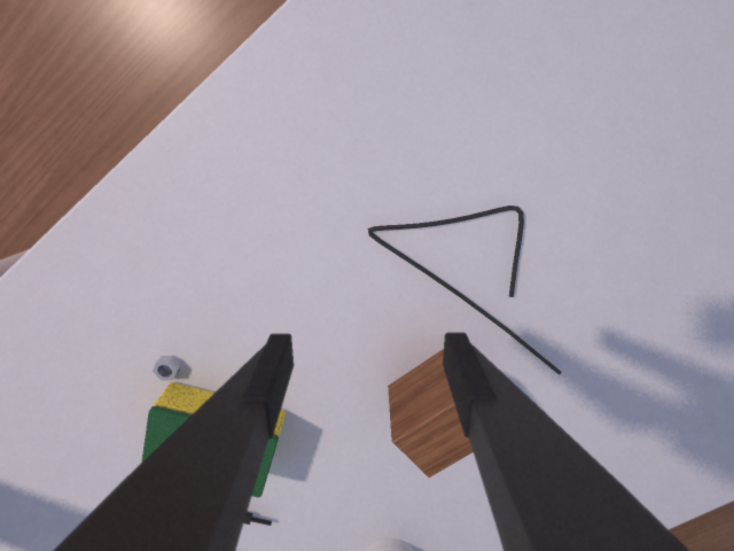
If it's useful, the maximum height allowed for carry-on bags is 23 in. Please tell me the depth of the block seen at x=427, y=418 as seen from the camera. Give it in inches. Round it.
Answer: 10 in
